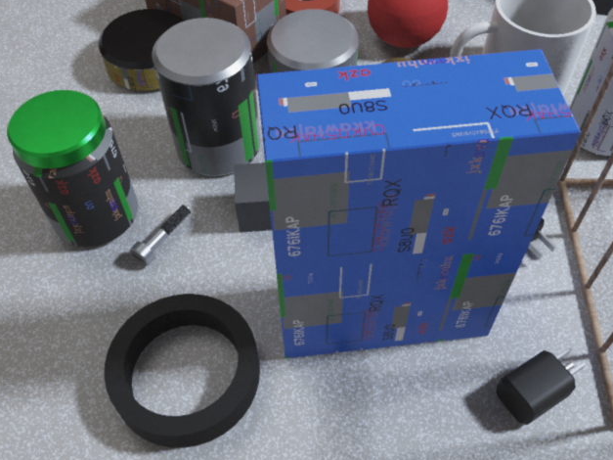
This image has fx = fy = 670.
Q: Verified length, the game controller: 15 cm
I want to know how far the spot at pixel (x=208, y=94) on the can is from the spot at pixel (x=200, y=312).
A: ~15.8 cm.
